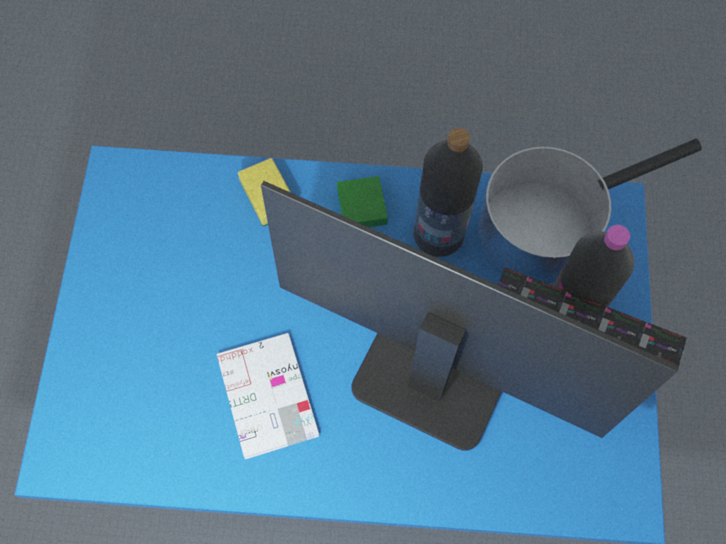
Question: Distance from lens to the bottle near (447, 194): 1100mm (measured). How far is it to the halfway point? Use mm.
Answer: 550mm

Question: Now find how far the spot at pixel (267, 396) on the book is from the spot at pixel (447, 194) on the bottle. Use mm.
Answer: 349mm

